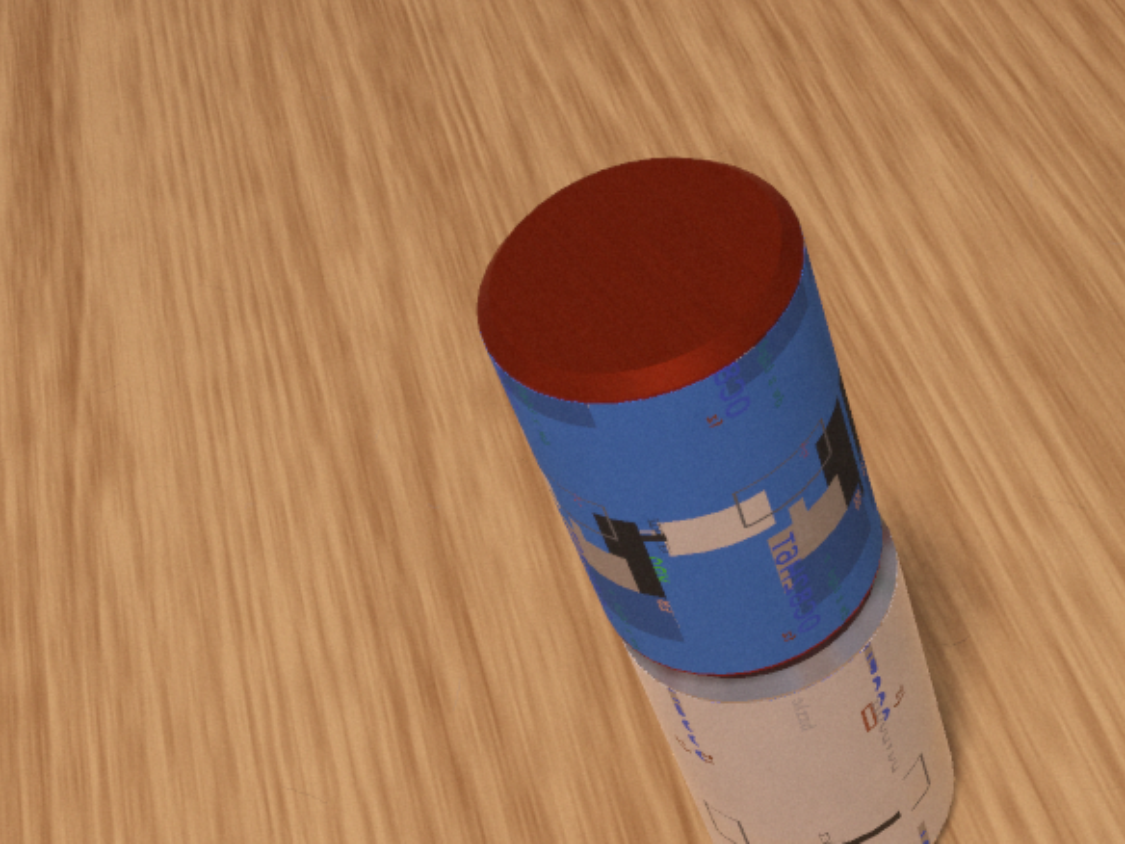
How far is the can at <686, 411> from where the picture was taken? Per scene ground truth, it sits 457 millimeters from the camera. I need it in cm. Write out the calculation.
Depth = 45.7 cm (your figure)
There's nothing to calculate: the depth is 45.7 cm.
